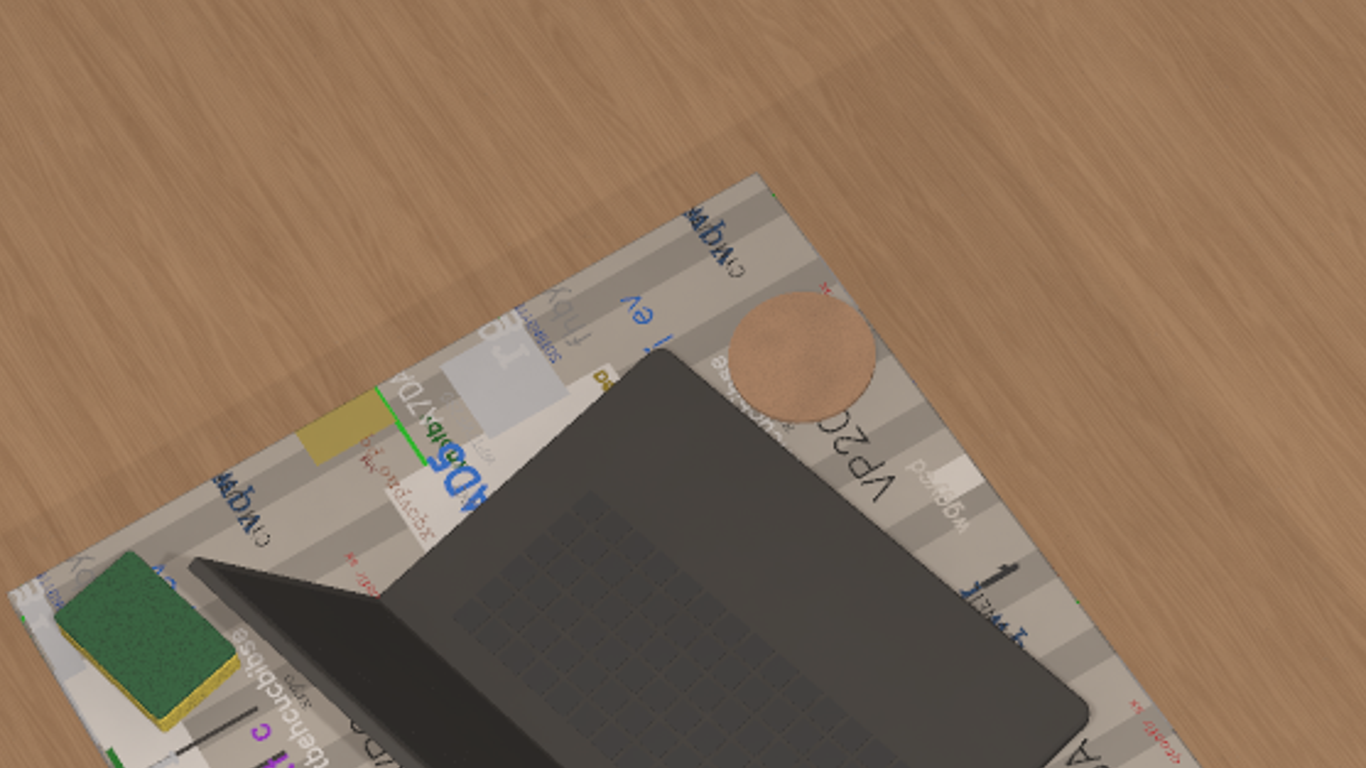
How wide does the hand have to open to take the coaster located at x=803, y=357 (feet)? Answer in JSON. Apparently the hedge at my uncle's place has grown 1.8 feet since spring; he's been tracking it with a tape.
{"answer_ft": 0.3}

